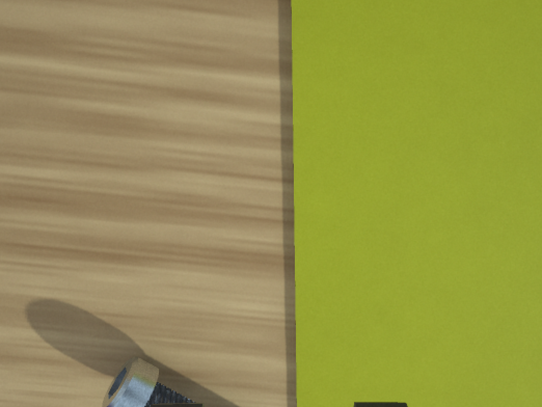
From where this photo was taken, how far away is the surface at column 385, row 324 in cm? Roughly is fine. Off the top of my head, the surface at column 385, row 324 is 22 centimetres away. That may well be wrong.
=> Roughly 15 centimetres.
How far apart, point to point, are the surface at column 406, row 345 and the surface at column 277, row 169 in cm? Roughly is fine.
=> Roughly 6 centimetres.
